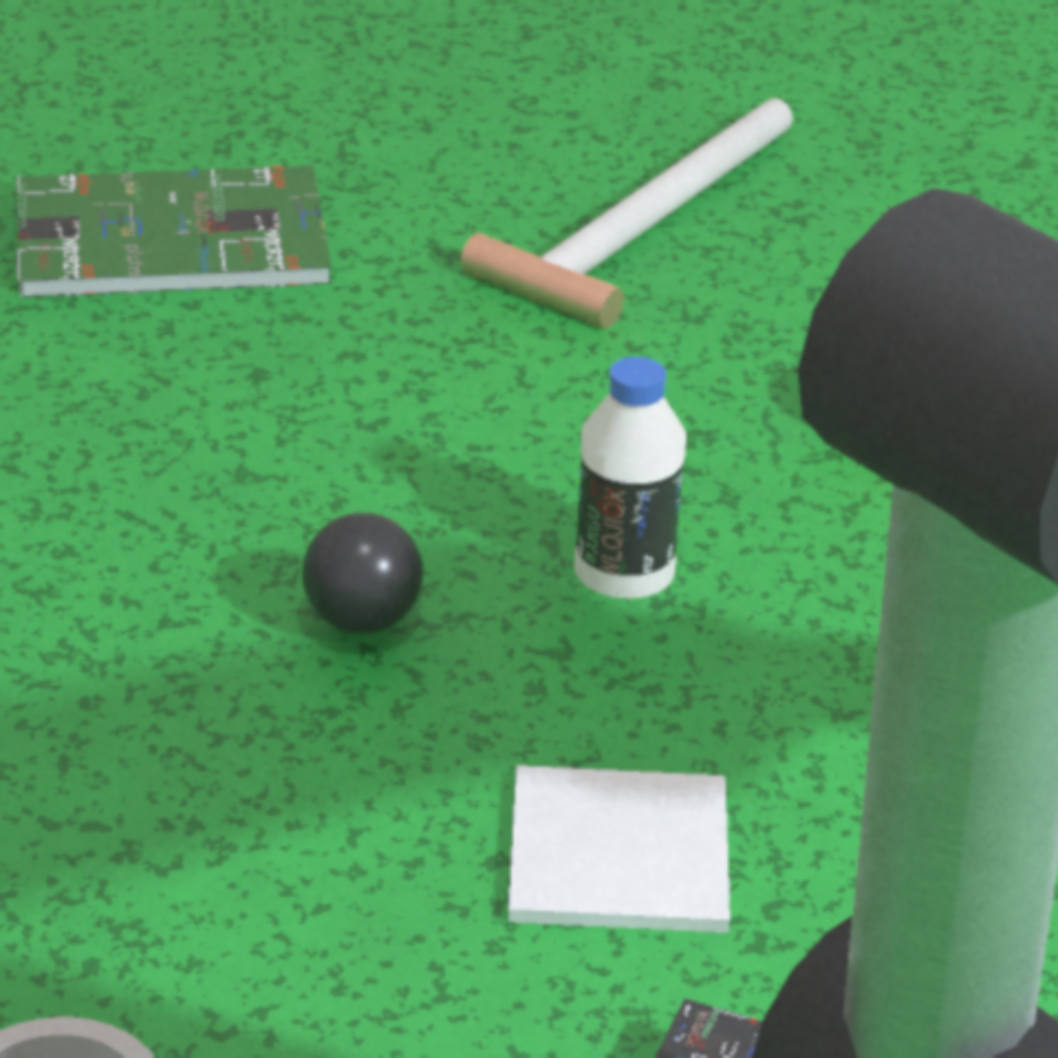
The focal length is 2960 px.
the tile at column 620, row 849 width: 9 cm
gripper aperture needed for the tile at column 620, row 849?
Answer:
9 cm
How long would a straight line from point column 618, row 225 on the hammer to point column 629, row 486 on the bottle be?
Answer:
approximately 32 cm
